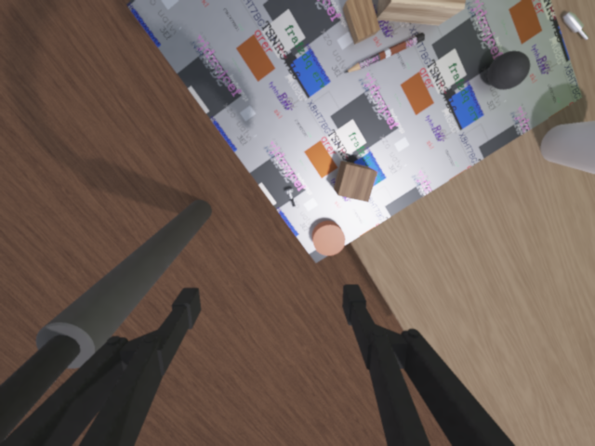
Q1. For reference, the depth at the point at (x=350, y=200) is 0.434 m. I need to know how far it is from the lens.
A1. 0.434 m

